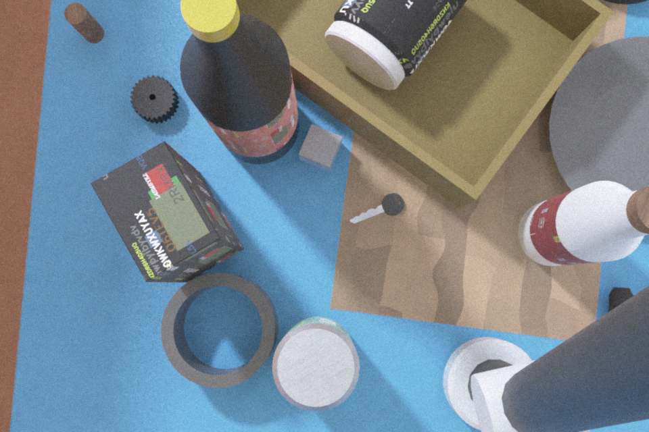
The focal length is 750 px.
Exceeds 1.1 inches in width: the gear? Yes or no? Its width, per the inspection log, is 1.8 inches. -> yes
